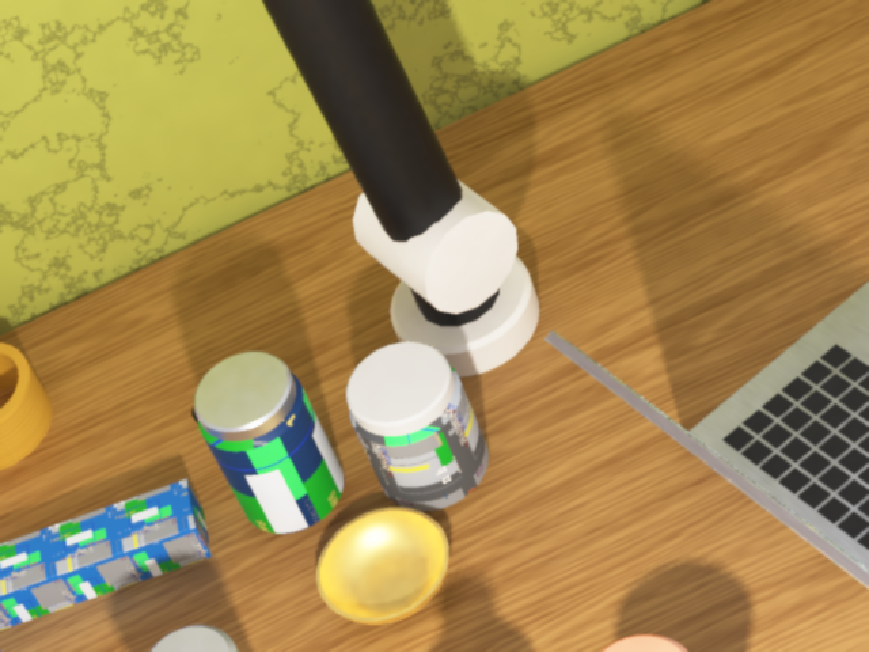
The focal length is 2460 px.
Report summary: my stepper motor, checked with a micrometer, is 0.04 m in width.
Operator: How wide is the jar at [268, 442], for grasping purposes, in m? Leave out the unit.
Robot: 0.08
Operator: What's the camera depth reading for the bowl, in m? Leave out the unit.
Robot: 1.74
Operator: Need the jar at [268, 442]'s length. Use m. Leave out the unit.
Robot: 0.14
